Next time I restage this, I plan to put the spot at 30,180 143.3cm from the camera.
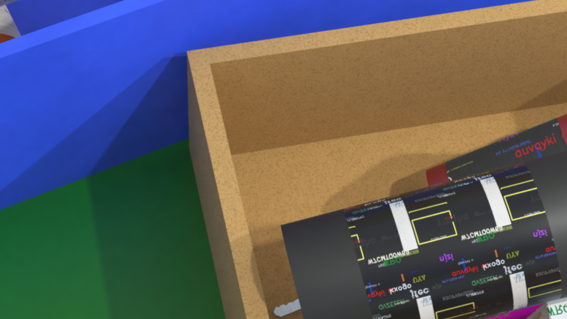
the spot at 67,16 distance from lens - 115.1cm
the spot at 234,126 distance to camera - 105.2cm
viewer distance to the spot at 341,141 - 109.4cm
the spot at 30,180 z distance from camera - 104.1cm
